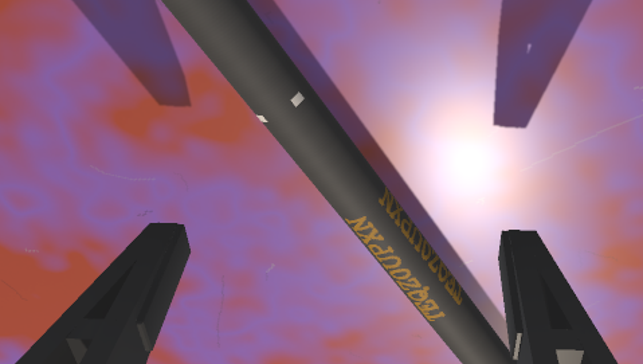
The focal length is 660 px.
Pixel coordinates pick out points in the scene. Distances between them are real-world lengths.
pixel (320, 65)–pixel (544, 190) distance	0.043 meters
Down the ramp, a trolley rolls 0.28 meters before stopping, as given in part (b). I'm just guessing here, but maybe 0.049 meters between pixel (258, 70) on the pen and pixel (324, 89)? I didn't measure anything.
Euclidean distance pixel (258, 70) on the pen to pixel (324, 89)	0.014 meters
